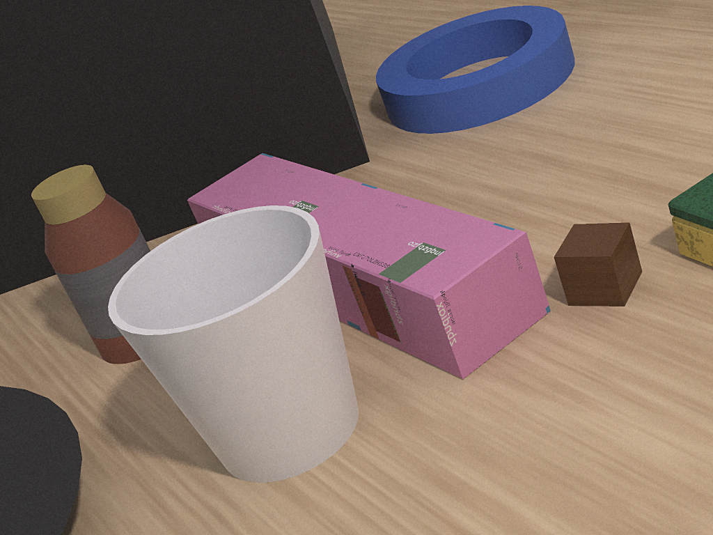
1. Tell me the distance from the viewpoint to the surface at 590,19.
~0.724m.
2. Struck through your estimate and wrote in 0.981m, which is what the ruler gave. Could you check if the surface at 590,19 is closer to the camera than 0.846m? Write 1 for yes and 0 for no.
0
